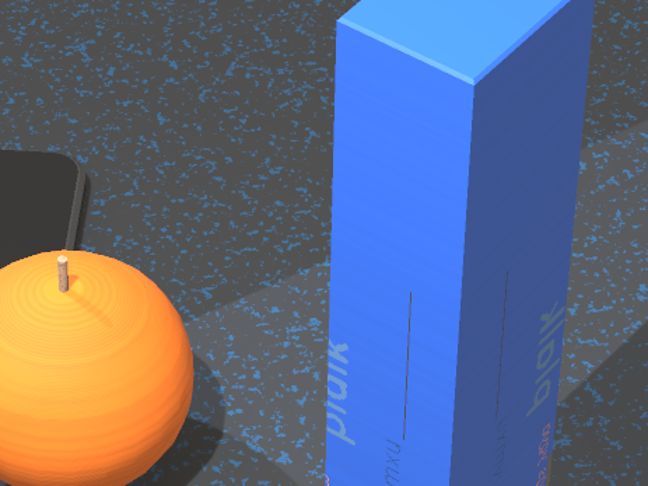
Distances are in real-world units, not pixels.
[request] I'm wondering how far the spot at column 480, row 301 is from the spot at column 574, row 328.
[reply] about 0.182 meters
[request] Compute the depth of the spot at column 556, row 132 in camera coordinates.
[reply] about 0.718 meters
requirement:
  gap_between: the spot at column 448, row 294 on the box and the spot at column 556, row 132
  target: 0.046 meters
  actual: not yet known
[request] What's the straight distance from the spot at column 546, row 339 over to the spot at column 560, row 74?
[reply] about 0.081 meters
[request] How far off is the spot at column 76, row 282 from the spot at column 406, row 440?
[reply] about 0.114 meters
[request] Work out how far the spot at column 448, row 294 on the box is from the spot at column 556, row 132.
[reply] about 0.042 meters
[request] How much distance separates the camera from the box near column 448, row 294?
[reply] about 0.715 meters
